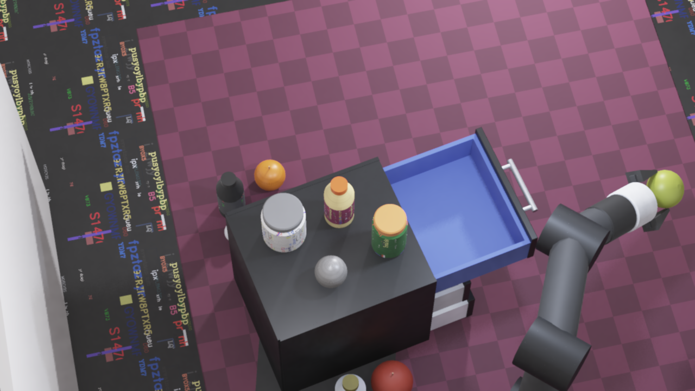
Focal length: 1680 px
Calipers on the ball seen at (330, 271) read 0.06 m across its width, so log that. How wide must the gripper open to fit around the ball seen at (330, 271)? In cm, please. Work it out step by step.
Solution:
Actual size ≈ 6.0 cm (your figure)
So the width is 6.0 cm.
